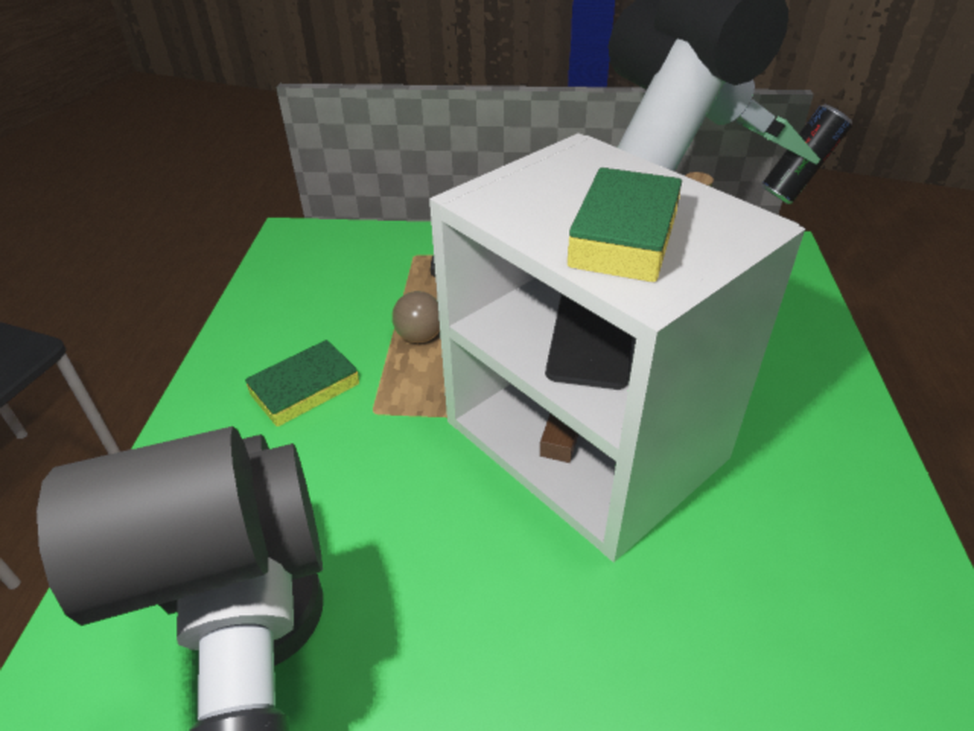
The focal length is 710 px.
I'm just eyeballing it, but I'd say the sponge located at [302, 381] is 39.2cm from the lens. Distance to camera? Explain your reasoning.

Physical size: about 11.6 cm
Edges: (258, 403), (347, 359)
Size in the image = sqrt((347 - 258)^2 + (403 - 359)^2) = 99 px
Depth = focal length * physical size / size in the image = 710 * 11.6 / 99 = 83.2 cm
